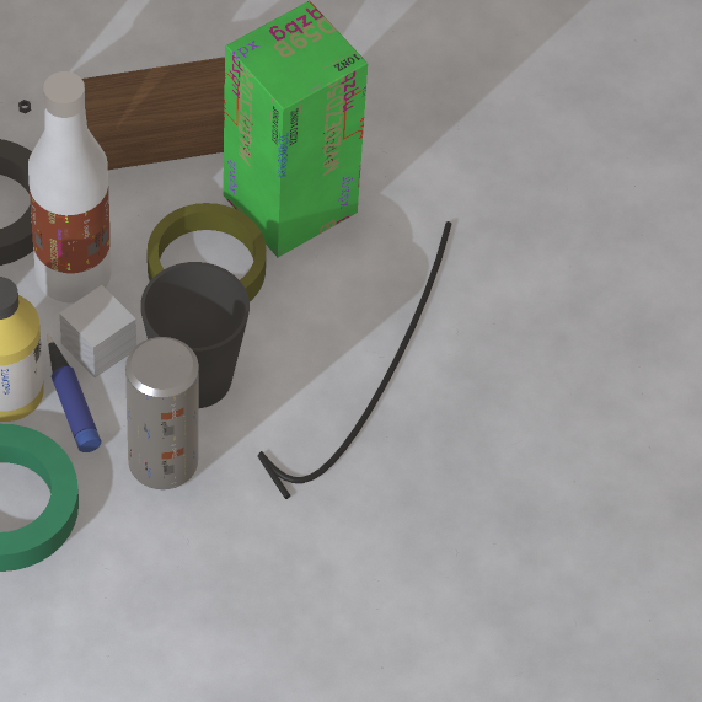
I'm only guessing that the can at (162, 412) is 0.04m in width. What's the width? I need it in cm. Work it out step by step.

Depth ≈ 241.0 cm
Edge pixels: (127, 413), (197, 413)
Apparent size = 197 − 127 = 70 px
Focal length ≈ 3290 px
Real size = depth × apparent size ÷ focal length = 241.0 × 70 ÷ 3290 = 5.1 cm
